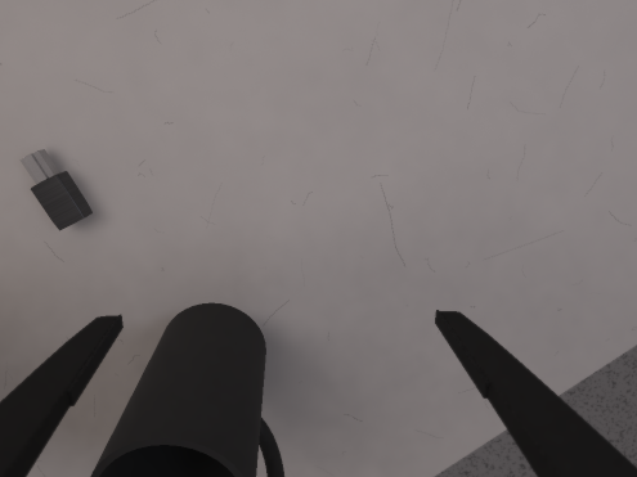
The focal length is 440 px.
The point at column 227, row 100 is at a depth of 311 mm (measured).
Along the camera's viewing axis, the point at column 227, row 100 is 311 mm out.
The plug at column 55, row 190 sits 306 mm from the camera.
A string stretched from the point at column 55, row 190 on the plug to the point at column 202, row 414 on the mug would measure 191 mm.
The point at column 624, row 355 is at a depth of 1641 mm.
